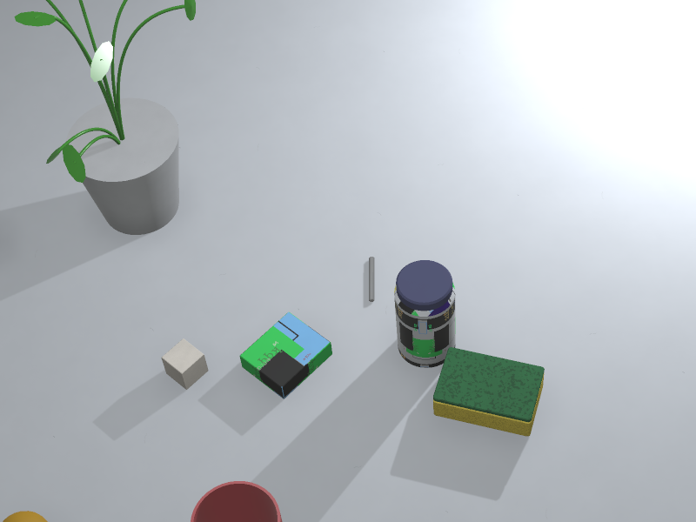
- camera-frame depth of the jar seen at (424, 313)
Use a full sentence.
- In camera coordinates, the jar seen at (424, 313) has a depth of 149 centimeters.
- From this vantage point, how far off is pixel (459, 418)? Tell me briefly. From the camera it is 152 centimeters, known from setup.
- Pixel (459, 418) sits 152 centimeters from the camera.
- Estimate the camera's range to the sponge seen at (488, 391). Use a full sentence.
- Relative to the camera, the sponge seen at (488, 391) sits at a depth of 150 centimeters.
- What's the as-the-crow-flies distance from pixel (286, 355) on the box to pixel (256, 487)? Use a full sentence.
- Measured in 3D, the distance from pixel (286, 355) on the box to pixel (256, 487) is 24 centimeters.
